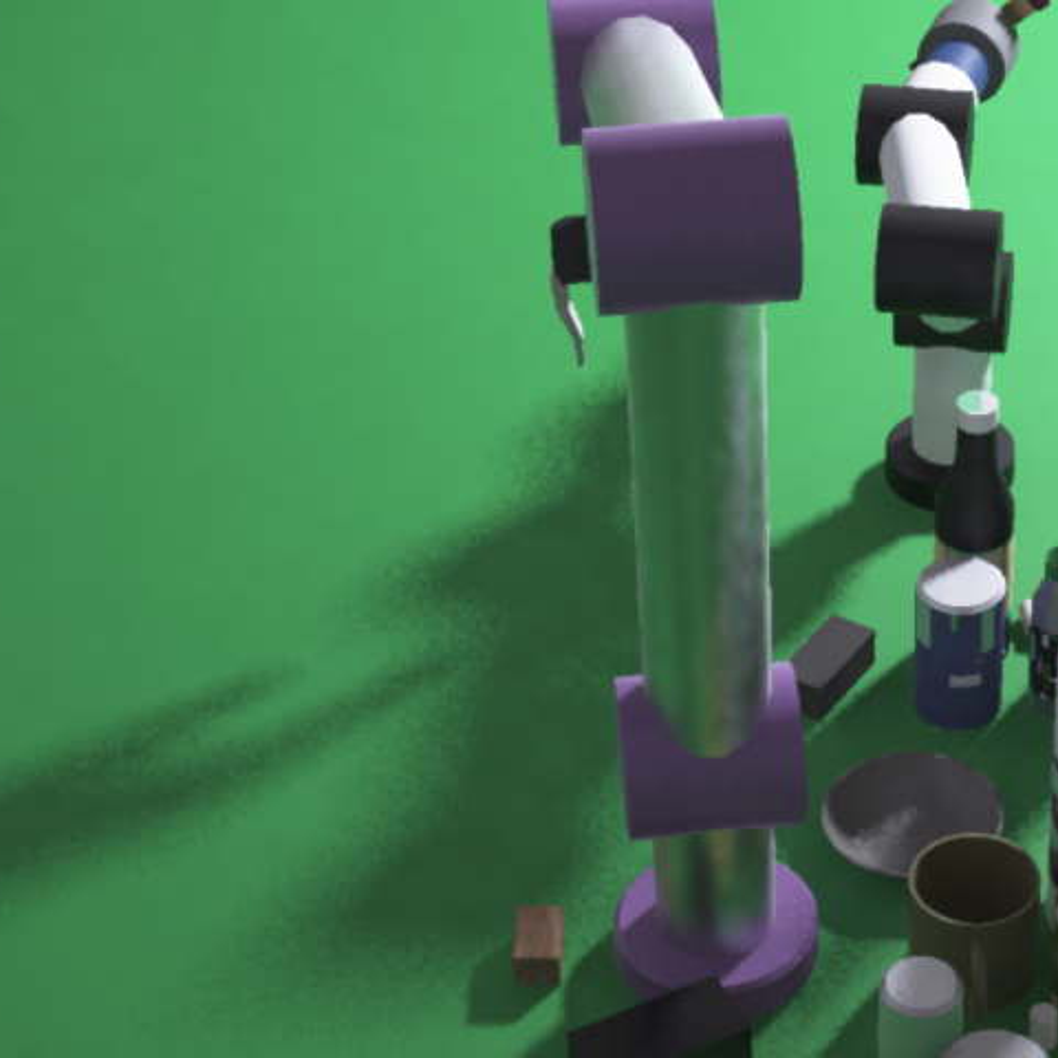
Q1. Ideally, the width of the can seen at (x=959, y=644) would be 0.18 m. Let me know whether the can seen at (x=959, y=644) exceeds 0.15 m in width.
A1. no

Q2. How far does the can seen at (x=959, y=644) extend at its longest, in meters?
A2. 0.13

